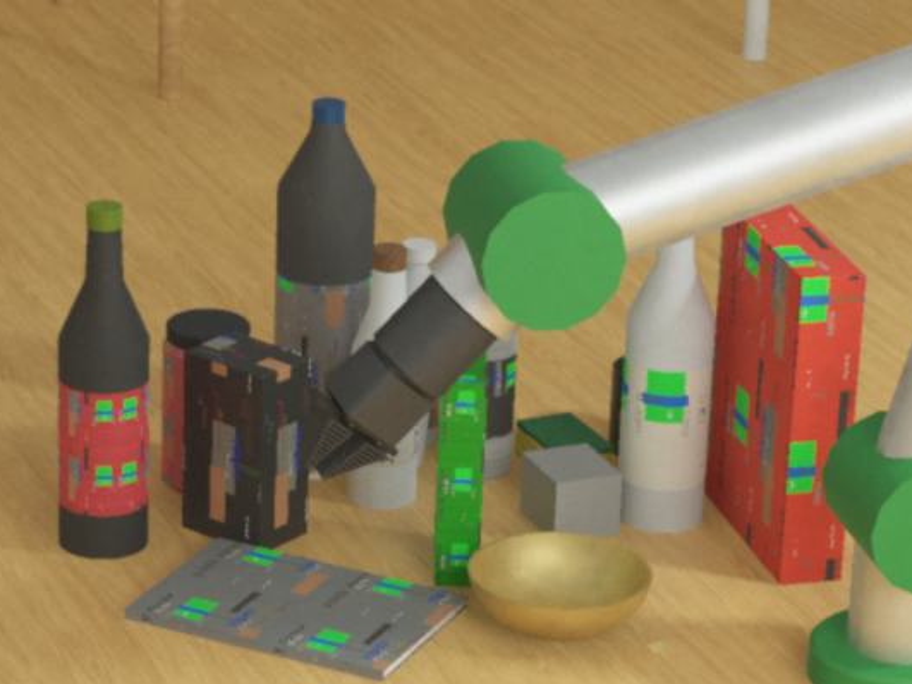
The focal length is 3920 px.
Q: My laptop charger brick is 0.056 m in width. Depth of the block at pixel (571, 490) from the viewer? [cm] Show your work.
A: Physical span ≈ 9.0 cm
Opposite edges: (520, 486), (620, 492)
Span in the image = sqrt((620 - 520)^2 + (492 - 486)^2) = 100 px
Distance from the camera = focal length * physical span / span in the image = 3920 * 9.0 / 100 = 352.8 cm
